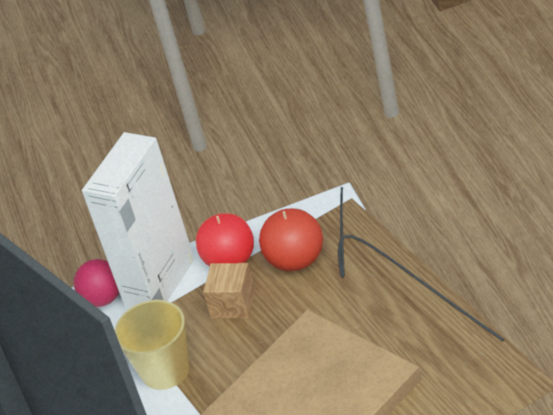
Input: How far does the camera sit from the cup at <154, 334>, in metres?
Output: 1.8
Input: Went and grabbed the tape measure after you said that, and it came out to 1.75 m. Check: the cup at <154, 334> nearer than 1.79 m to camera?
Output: yes
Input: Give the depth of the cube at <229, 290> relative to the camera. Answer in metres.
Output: 1.76
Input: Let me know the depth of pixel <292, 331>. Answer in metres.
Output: 1.73
